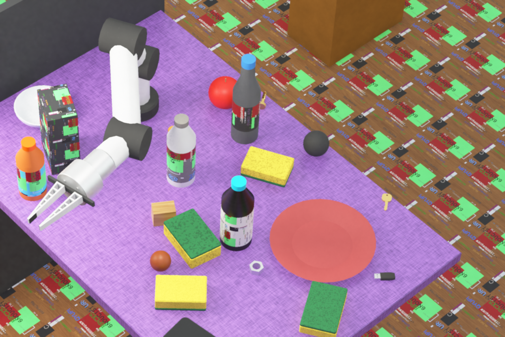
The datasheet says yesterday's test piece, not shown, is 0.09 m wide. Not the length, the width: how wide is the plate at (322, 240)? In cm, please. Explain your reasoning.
Depth ≈ 316.7 cm
Opposite edges: (270, 236), (375, 245)
Span in pixels = sqrt((375 - 270)^2 + (245 - 236)^2) = 105 px
Focal length ≈ 1540 px
Real span = depth * span in pixels / focal length = 316.7 * 105 / 1540 = 21.6 cm
